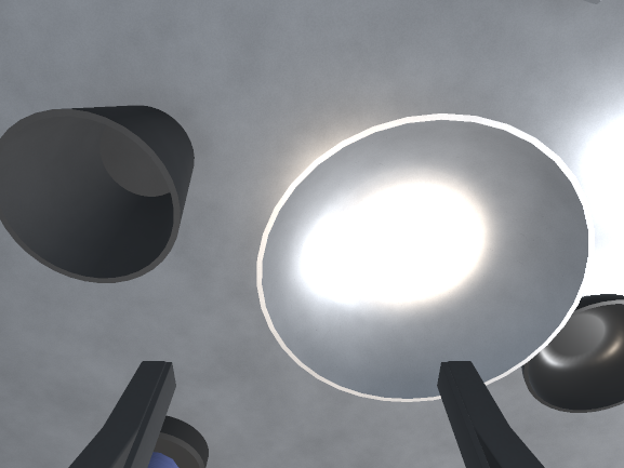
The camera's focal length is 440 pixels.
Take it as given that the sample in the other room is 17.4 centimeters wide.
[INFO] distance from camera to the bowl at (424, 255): 30.1 centimeters
